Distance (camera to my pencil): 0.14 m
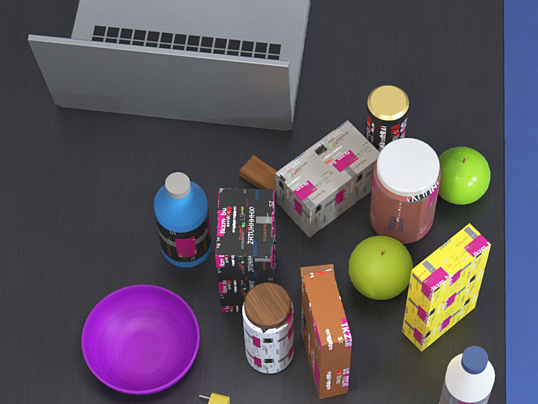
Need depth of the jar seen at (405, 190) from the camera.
1.84 m or so.

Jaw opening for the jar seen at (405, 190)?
Something like 0.08 m.

